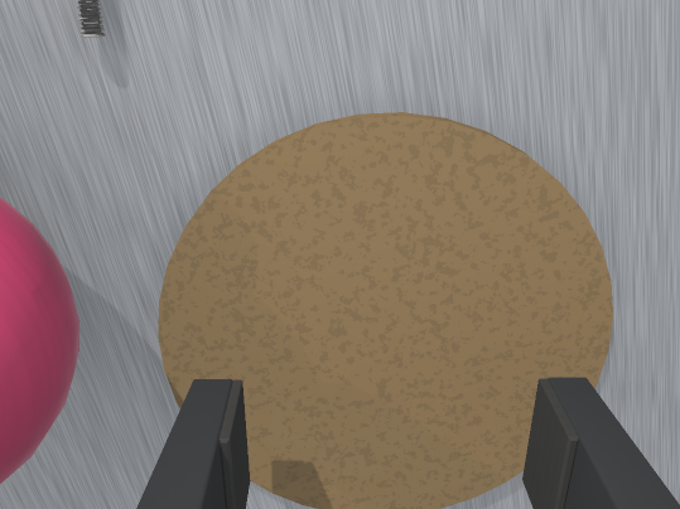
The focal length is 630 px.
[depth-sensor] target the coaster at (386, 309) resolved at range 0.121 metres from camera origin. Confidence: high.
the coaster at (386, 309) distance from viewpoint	0.121 metres
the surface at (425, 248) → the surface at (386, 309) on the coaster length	0.014 metres
